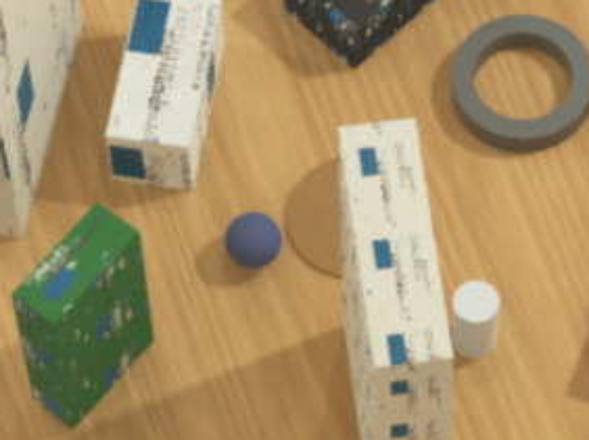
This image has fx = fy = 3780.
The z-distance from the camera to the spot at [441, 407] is 251 centimetres.
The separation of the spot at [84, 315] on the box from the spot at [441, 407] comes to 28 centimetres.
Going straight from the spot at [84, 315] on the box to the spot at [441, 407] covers 28 centimetres.
